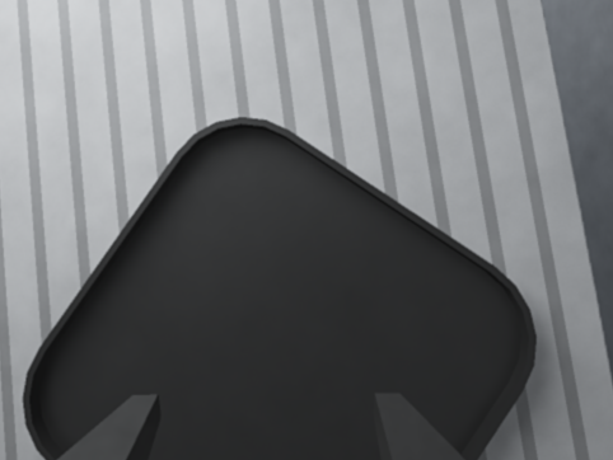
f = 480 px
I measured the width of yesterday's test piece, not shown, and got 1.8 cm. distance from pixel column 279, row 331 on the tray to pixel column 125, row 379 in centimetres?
~11.6 cm.
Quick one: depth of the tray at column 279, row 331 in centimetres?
~34.1 cm.
